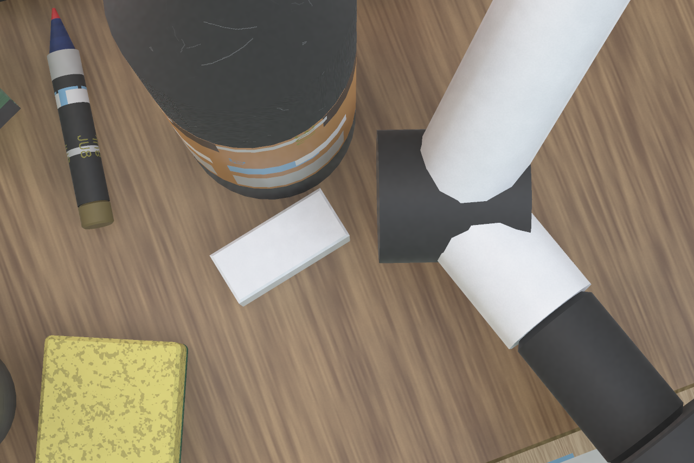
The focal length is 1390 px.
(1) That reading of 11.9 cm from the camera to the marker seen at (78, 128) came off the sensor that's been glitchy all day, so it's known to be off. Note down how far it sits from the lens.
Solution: approx. 69.2 cm
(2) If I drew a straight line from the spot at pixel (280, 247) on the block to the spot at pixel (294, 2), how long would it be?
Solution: approx. 24.1 cm
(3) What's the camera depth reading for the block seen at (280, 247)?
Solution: approx. 67.2 cm
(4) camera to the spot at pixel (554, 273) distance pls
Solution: approx. 59.2 cm
